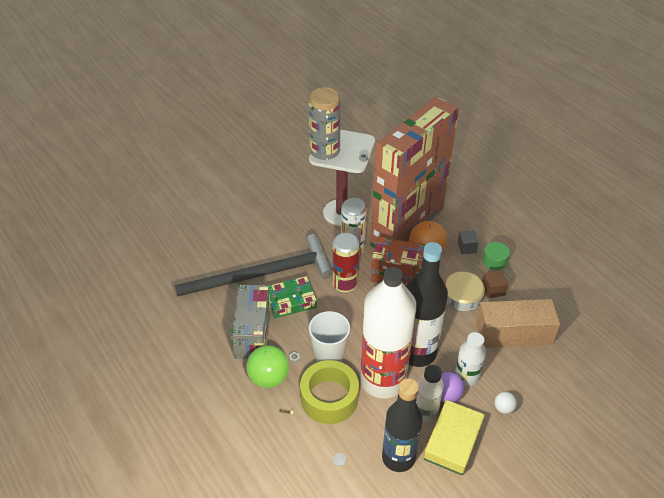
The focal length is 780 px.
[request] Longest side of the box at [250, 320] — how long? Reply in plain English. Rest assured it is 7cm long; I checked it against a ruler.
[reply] Along its longest axis, the box at [250, 320] measures 7cm.
